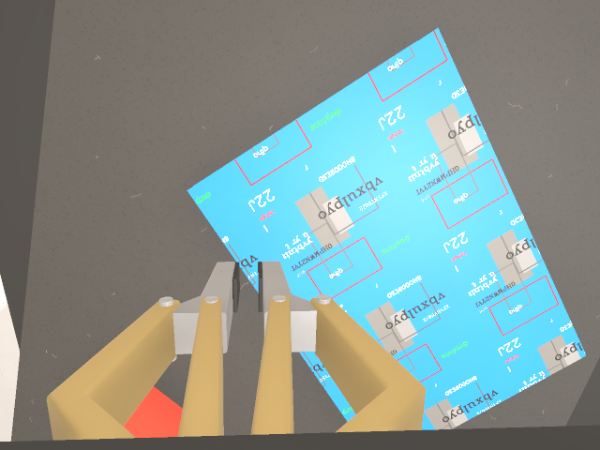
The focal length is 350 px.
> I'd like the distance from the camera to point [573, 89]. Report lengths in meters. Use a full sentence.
The scene depth at point [573, 89] is 0.225 meters.
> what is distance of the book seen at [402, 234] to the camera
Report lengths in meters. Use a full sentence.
The camera sees the book seen at [402, 234] at a depth of 0.208 meters.
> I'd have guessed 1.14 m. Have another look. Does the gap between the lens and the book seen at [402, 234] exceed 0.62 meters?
no
